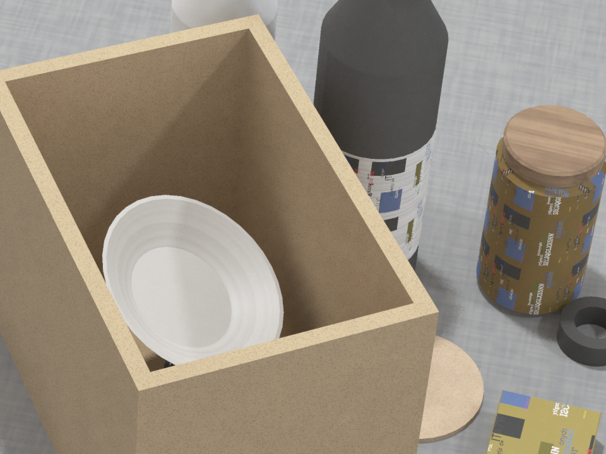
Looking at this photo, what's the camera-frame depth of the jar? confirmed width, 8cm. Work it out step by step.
True size: about 8.0 cm (your figure)
Edges: (488, 200), (596, 218)
Apparent size = sqrt((596 - 488)^2 + (218 - 200)^2) = 109 px
Focal length: about 2710 px
Depth = focal length * true size / apparent size = 2710 * 8.0 / 109 = 198.9 cm
